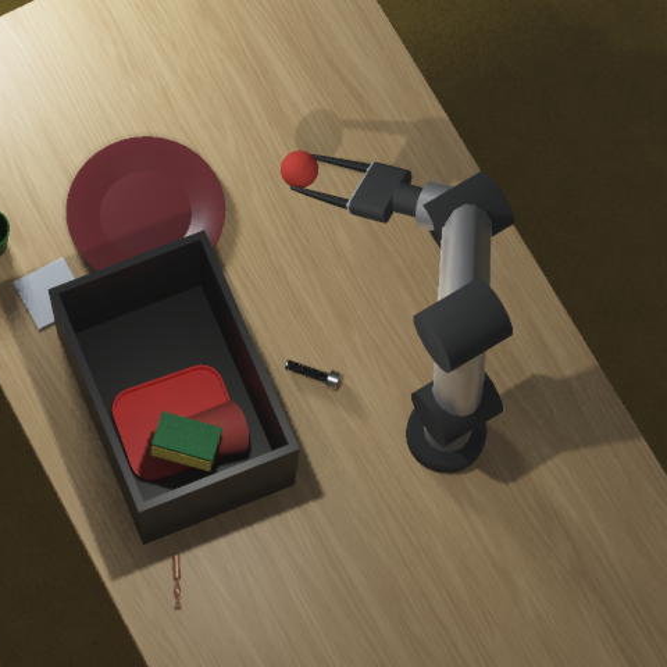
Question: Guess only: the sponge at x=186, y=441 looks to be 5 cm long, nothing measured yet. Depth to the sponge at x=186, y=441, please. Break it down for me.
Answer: True size ~ 9.6 cm
Opposite edges: (156, 432), (216, 449)
Size in the image = sqrt((216 - 156)**2 + (449 - 432)**2) = 62 px
Focal length ~ 2310 px
Distance = focal length * true size / size in the image = 2310 * 9.6 / 62 = 357.7 cm
